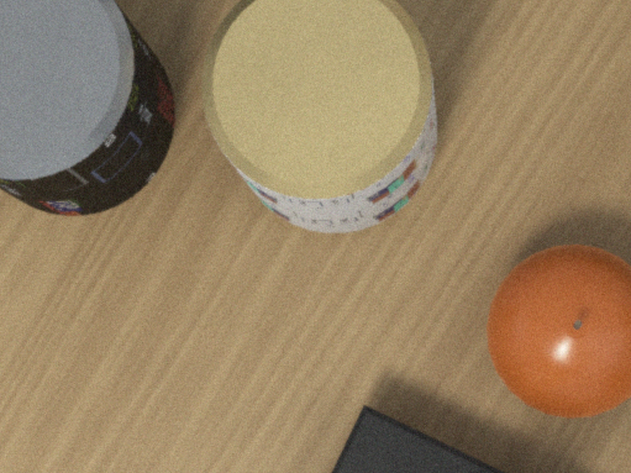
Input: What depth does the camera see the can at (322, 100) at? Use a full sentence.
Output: The distance from the camera to the can at (322, 100) is 0.72 metres.
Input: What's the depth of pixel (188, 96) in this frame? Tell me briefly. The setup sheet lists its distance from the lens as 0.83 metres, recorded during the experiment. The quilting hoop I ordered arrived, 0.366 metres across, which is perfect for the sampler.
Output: The z-distance from the camera to pixel (188, 96) is 0.83 metres.
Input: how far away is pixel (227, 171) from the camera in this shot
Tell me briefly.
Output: The range from the camera to pixel (227, 171) is 0.826 metres.
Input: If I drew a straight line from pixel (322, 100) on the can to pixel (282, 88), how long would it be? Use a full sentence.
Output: From pixel (322, 100) on the can to pixel (282, 88) it is 0.014 metres.
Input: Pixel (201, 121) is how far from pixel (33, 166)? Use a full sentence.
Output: A string stretched from pixel (33, 166) to pixel (201, 121) would measure 0.12 metres.
